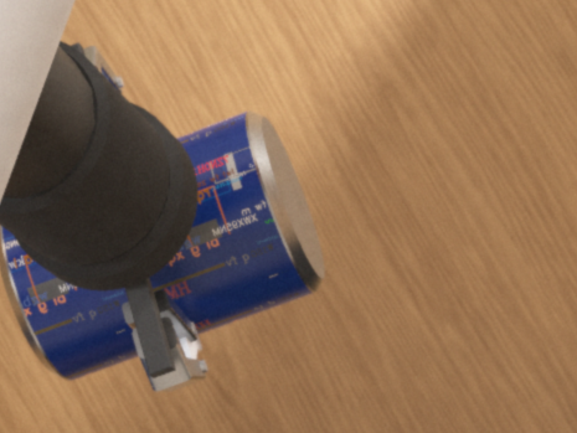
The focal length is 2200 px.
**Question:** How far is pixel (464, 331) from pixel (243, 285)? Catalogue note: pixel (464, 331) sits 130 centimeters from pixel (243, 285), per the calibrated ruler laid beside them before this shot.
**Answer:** 130 centimeters

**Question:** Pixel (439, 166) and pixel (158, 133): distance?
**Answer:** 139.2 centimeters

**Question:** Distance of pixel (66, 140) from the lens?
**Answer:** 85.1 centimeters

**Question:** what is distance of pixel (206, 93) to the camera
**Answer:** 235.6 centimeters

